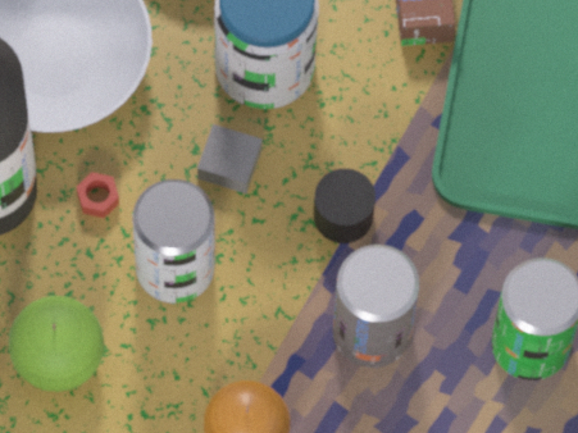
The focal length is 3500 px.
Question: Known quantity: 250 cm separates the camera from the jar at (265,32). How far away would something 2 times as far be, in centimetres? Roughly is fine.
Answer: That comes to 500 cm.

